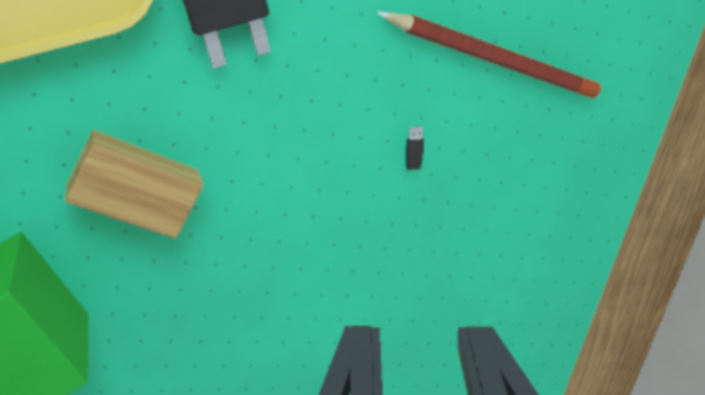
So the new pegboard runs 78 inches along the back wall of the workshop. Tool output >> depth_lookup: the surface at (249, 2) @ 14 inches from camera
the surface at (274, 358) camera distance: 18.6 inches
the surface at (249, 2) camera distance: 14 inches
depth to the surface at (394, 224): 18.1 inches
